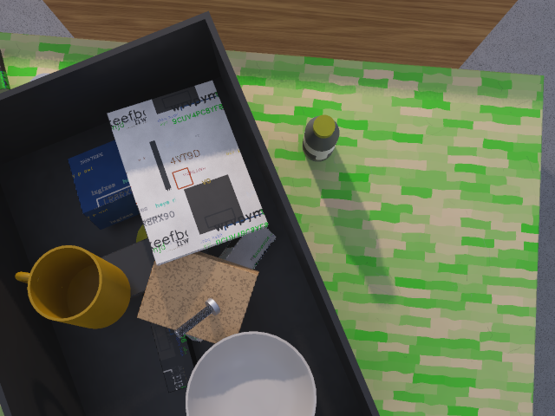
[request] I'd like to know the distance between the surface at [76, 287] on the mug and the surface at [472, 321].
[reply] about 582 mm
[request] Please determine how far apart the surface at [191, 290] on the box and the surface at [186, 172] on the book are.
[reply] about 155 mm
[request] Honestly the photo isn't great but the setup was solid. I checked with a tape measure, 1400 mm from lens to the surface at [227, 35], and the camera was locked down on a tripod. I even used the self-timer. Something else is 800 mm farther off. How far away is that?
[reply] 2200 mm
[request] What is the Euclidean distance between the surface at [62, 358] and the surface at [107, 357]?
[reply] about 63 mm
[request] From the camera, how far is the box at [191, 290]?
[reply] about 774 mm
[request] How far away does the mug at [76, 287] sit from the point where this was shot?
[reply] about 786 mm
